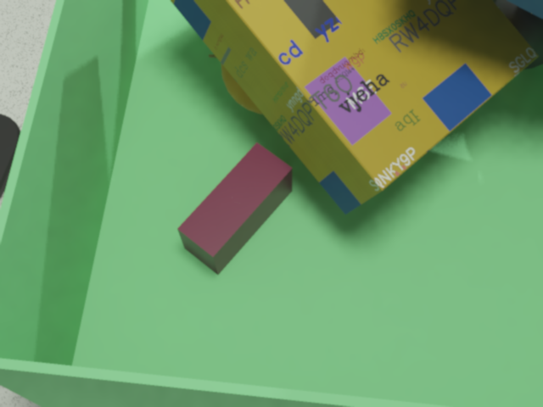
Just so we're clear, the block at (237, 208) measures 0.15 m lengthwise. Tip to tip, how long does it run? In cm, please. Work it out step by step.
Physical size ~ 15.0 cm (from the question)
There's nothing to calculate: the length is 15.0 cm.
